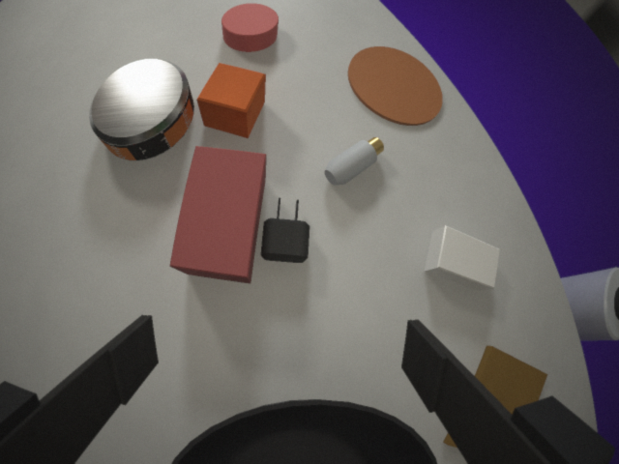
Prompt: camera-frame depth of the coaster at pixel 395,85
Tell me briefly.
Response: Depth: 27.2 cm.

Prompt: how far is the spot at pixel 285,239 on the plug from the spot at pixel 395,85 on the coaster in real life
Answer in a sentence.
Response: It comes to 18.7 cm.

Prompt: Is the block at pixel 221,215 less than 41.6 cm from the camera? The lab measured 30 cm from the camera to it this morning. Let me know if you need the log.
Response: Yes.

